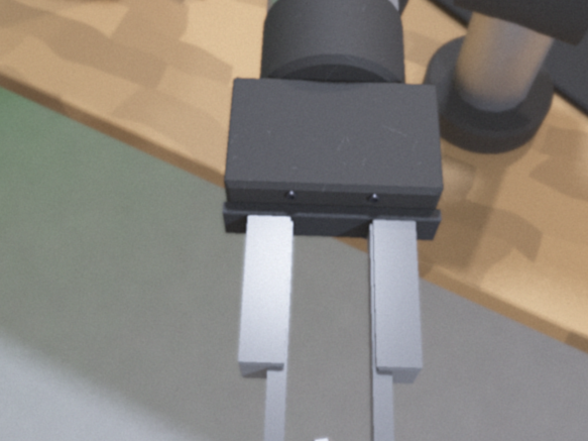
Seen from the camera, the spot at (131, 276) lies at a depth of 126 cm.
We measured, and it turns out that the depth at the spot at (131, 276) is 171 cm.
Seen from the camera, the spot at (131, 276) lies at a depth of 171 cm.
